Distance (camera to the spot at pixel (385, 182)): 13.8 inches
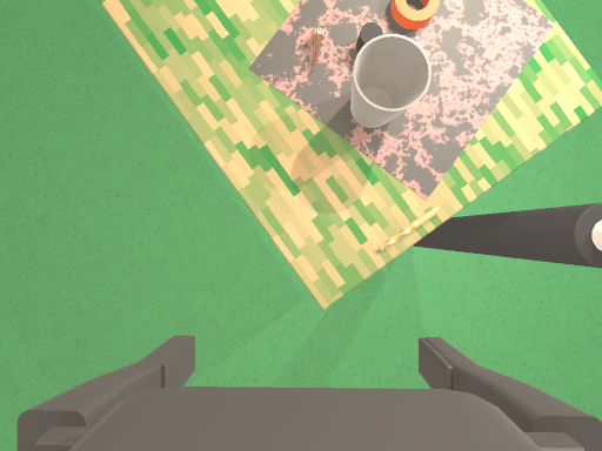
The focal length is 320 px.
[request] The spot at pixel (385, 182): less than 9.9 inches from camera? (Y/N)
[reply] N
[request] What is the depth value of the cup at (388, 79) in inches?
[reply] 13 inches
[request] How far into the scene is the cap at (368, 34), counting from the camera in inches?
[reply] 13 inches
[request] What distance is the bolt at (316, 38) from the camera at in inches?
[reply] 13.5 inches
